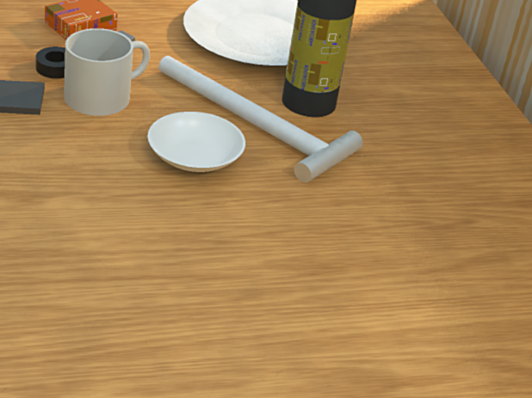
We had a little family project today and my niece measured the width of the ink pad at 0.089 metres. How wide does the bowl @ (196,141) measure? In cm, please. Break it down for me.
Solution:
Distance from the camera ≈ 128.6 cm
Edge pixels: (149, 141), (244, 141)
Size in pixels = 244 - 149 = 95 px
Focal length ≈ 1020 px
Physical size = distance from the camera × size in pixels / focal length = 128.6 × 95 / 1020 = 12.0 cm
